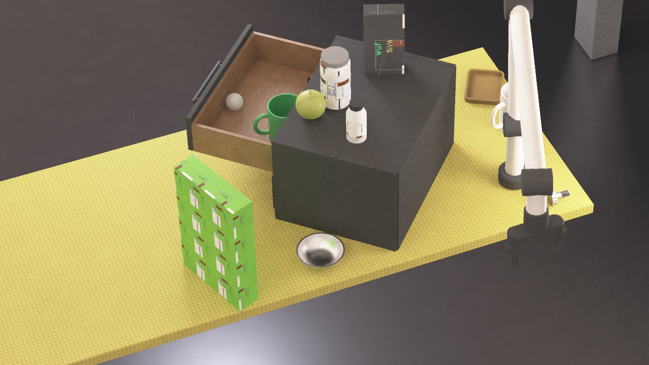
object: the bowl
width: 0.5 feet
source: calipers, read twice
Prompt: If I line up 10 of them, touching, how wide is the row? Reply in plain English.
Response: That would be 5 feet.

